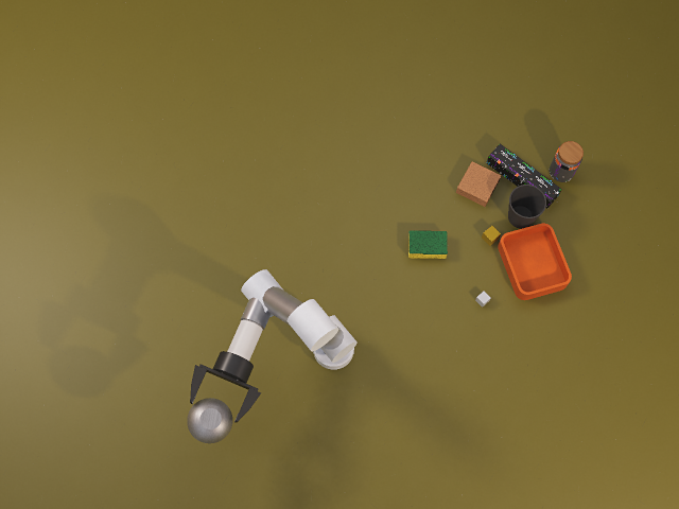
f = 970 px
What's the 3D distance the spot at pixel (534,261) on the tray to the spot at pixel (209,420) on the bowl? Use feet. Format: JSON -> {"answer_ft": 2.8}
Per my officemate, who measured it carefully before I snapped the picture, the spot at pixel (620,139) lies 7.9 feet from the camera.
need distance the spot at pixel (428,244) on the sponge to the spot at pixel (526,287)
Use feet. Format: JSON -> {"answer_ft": 0.8}
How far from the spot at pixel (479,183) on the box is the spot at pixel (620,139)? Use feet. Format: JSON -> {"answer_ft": 1.3}
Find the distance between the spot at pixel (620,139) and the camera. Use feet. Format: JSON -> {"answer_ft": 7.9}
